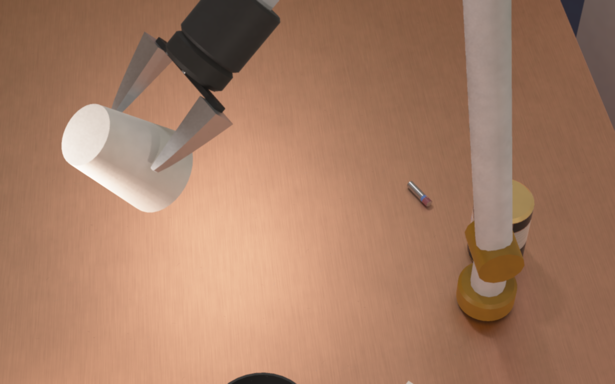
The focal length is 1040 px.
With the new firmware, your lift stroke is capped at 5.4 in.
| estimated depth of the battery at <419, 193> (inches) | 56.3 |
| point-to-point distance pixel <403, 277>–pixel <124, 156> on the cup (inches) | 20.1 |
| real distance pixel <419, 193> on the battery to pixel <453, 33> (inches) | 13.6 |
